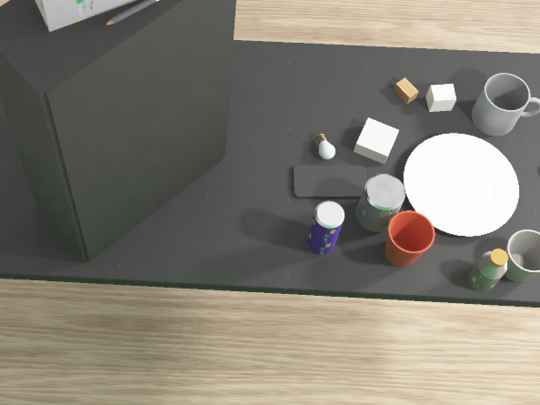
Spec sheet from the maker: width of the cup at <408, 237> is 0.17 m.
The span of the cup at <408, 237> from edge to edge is 0.17 m.
